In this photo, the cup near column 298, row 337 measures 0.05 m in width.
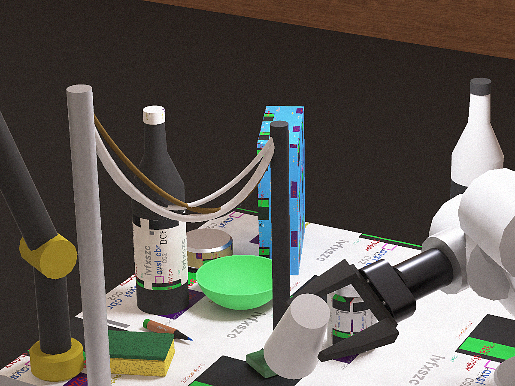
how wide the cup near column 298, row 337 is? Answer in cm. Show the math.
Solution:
Real size ≈ 5.0 cm (from the question)
There's nothing to calculate: the width is 5.0 cm.
